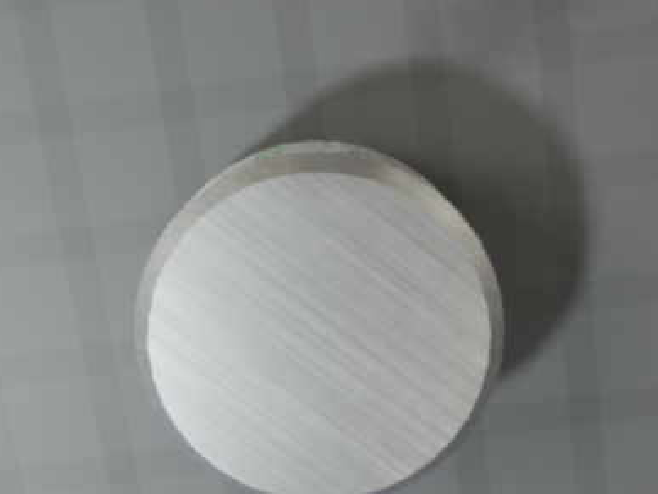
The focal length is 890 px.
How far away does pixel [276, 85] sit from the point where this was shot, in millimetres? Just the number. 224
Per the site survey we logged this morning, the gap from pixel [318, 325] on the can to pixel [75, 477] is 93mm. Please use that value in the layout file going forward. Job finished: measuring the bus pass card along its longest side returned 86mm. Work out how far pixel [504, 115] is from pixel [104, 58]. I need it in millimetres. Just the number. 102
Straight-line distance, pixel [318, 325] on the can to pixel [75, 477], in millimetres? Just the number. 93
